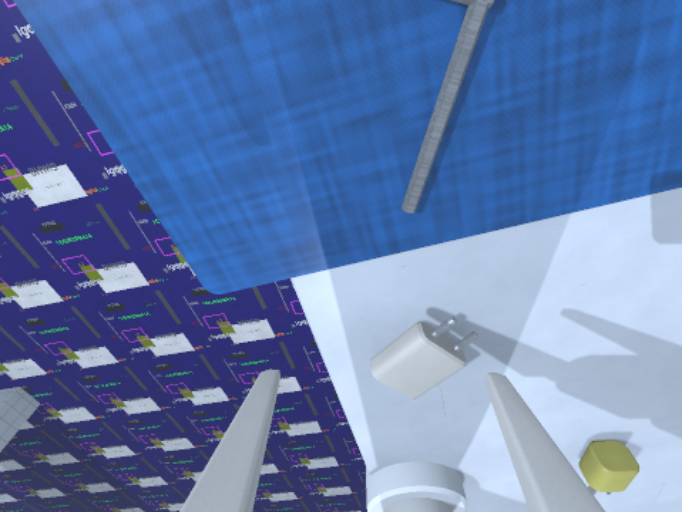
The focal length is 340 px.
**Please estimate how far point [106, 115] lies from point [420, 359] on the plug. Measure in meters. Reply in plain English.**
Straight line: 0.196m.

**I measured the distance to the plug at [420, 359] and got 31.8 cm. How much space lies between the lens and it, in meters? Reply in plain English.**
No need to estimate: it's 0.318m.

